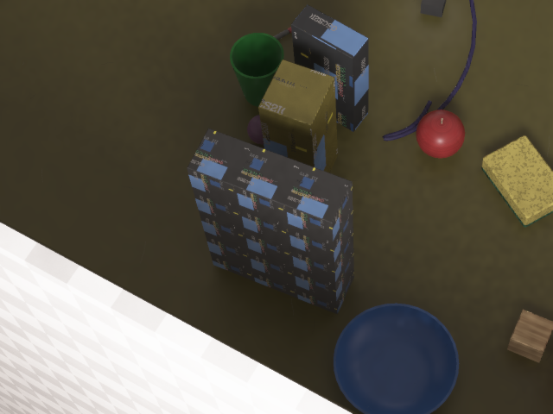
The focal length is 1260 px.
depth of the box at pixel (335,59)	156 centimetres
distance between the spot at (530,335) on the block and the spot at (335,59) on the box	41 centimetres
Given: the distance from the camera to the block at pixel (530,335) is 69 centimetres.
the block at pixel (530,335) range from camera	69 centimetres
